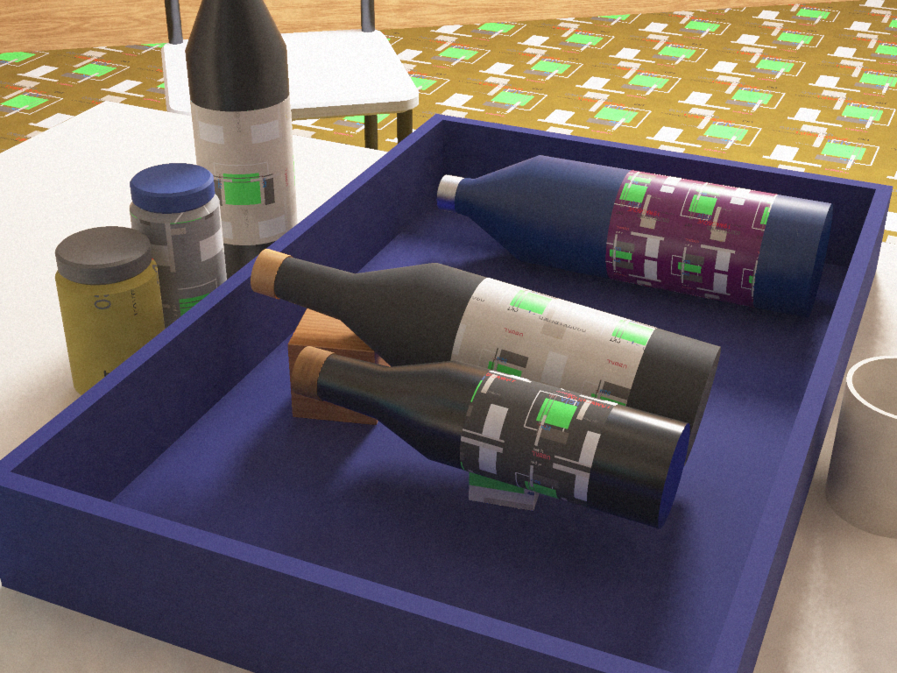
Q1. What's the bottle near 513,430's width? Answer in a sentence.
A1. The span of the bottle near 513,430 from edge to edge is 59 millimeters.

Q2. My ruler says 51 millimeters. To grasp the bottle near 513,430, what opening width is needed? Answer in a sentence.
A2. Edge to edge, the bottle near 513,430 spans 51 millimeters.

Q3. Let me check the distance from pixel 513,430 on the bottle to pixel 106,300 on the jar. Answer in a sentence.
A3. From pixel 513,430 on the bottle to pixel 106,300 on the jar it is 259 millimeters.

